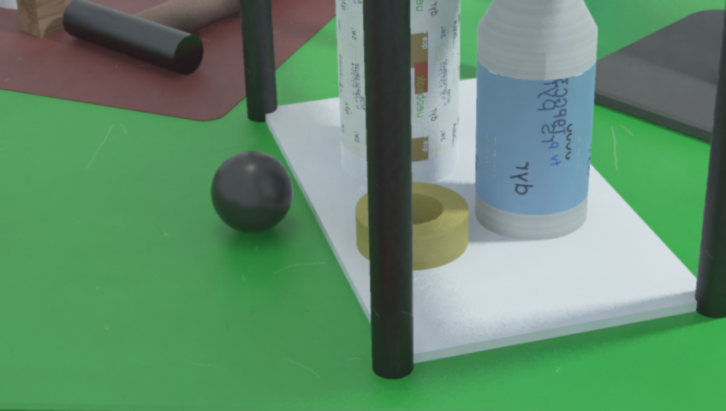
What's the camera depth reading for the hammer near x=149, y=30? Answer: Around 0.93 m.
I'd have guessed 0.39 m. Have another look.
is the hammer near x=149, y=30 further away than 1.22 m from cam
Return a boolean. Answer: False
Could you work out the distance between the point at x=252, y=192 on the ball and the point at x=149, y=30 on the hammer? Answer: Around 0.249 m.
